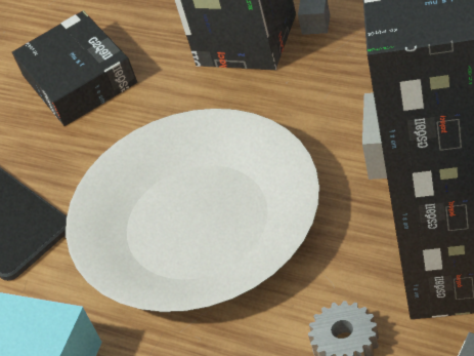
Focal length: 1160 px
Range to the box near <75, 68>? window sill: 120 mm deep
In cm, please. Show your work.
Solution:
Real span: about 7.7 cm
Endpoints: (34, 91), (113, 43)
Apparent span = sqrt((113 - 34)^2 + (91 - 43)^2) = 92 px
Distance from the camera = focal length * real span / apparent span = 1160 * 7.7 / 92 = 97.1 cm
